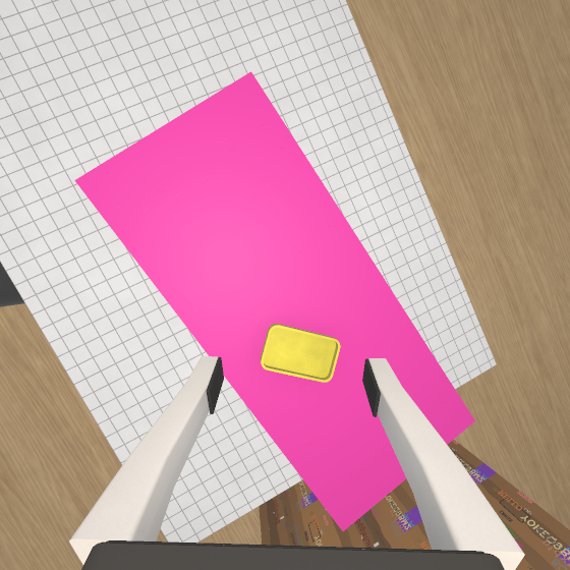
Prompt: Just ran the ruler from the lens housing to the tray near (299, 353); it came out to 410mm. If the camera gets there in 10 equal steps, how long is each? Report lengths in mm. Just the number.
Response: 41

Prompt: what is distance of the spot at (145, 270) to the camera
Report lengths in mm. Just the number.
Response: 377

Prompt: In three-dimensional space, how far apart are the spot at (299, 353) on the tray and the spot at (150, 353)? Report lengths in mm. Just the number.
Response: 200

